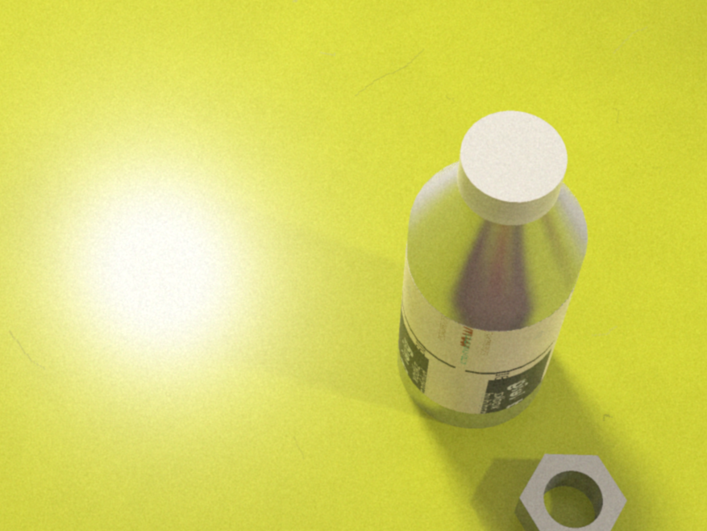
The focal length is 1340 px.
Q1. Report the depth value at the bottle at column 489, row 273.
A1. 15.5 in

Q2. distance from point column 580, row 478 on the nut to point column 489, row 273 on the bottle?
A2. 4.4 in

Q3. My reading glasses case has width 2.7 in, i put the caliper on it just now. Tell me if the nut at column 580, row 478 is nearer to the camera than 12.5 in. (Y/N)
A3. N

